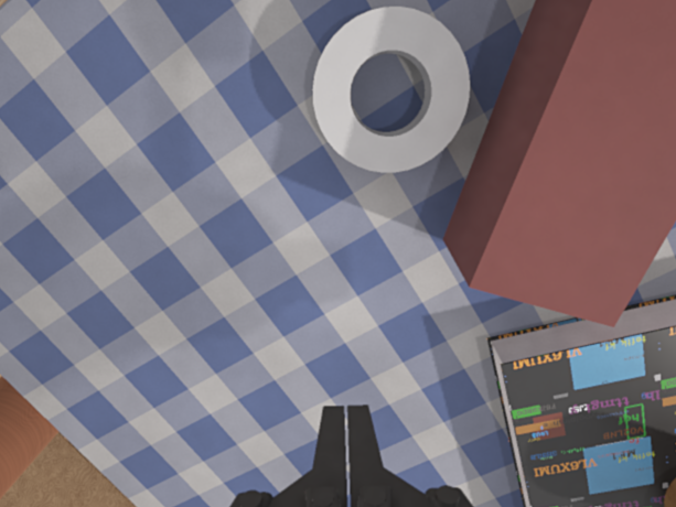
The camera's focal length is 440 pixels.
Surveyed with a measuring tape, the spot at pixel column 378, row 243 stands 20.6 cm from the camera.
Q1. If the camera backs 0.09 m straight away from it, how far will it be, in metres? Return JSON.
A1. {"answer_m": 0.296}

